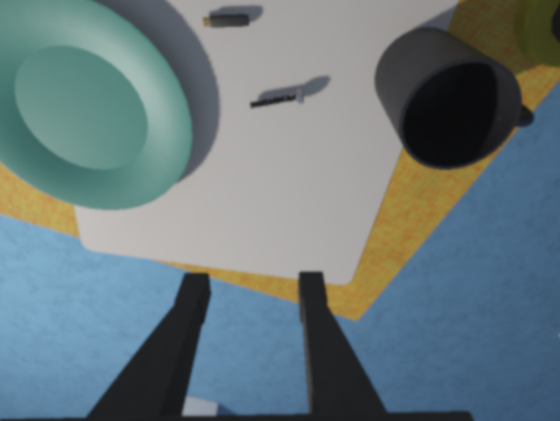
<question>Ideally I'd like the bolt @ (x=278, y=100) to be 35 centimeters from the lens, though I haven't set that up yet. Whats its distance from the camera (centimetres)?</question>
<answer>38 centimeters.</answer>
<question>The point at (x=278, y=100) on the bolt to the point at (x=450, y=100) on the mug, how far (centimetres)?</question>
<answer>17 centimeters or so.</answer>
